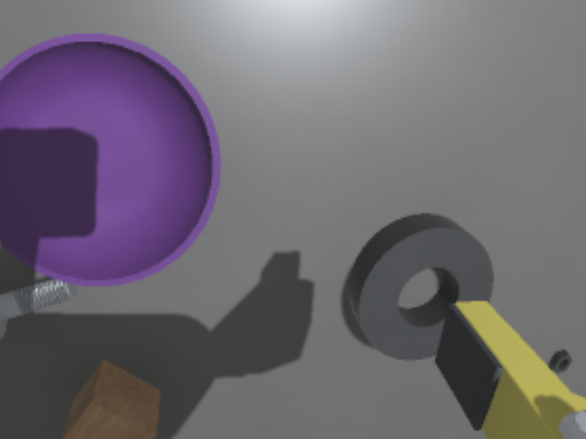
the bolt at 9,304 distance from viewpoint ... 19.9cm
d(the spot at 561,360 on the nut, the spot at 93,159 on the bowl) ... 29.2cm
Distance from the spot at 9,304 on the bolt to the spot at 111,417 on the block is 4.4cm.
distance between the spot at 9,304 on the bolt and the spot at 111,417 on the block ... 4.4cm
